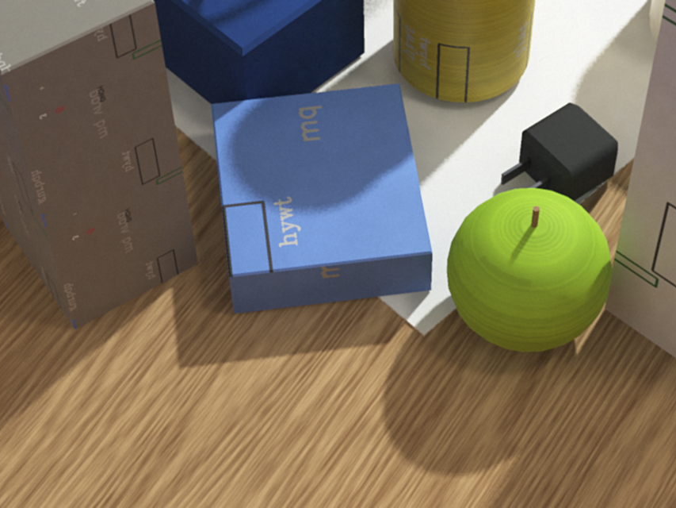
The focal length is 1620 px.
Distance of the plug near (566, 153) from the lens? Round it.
67 cm
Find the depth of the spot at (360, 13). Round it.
71 cm
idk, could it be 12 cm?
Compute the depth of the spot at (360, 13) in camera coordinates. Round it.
71 cm
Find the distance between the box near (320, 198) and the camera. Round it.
65 cm
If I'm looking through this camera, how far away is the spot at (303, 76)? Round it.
70 cm
